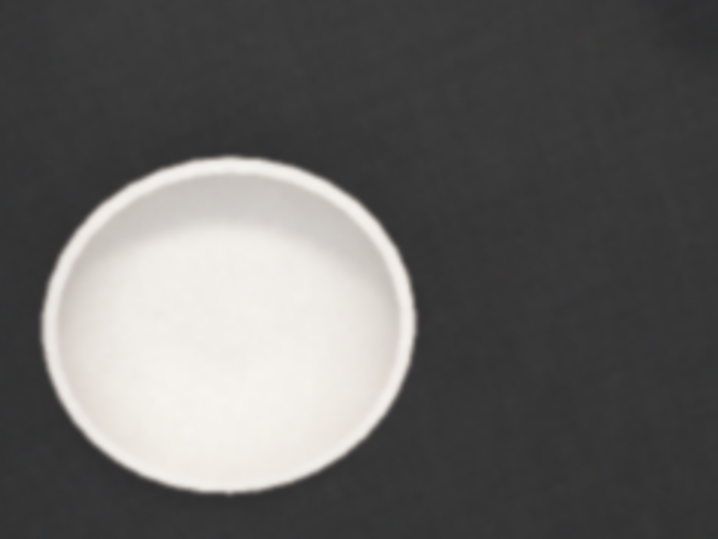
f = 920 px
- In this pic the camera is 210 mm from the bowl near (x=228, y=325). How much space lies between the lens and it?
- 210 mm
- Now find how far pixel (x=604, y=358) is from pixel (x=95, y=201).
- 128 mm
